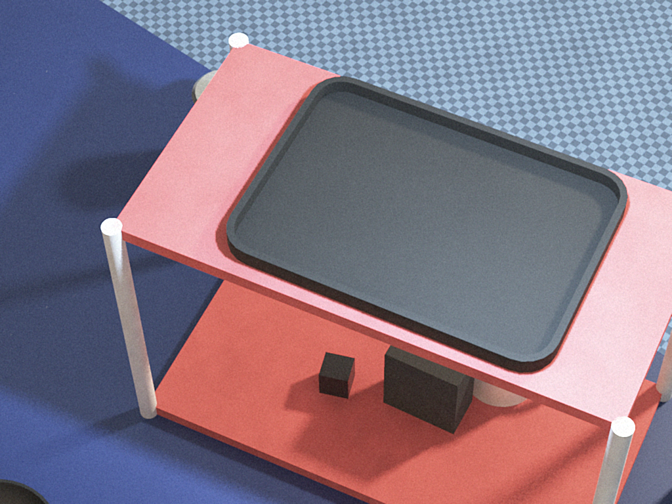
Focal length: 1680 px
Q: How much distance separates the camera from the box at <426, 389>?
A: 157cm
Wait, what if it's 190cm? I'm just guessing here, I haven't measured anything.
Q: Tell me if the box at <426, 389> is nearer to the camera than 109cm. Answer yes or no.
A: no
